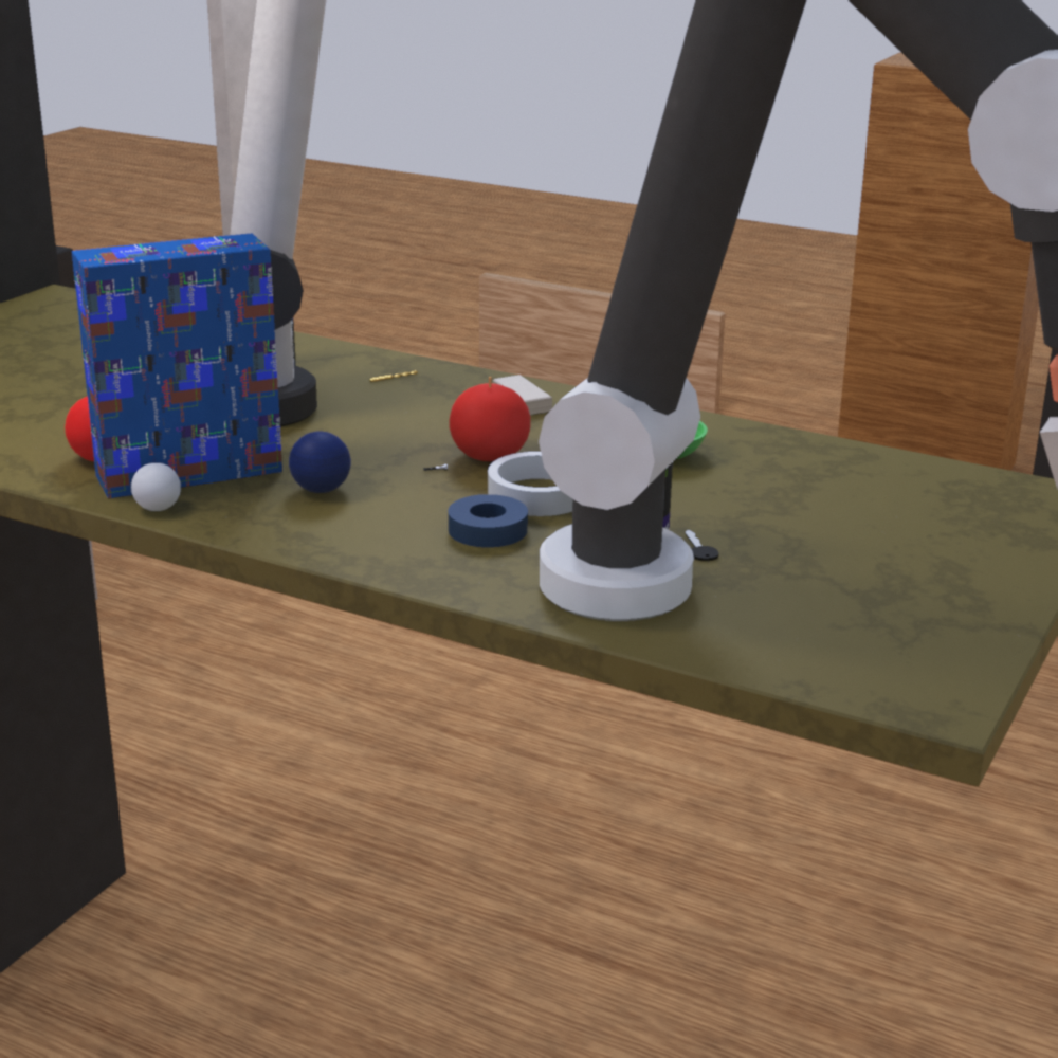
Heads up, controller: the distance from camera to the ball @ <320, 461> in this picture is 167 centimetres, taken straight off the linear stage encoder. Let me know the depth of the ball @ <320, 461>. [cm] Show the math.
Distance from the camera = 167.0 cm (as stated)
There's nothing to calculate: the depth is 167.0 cm.
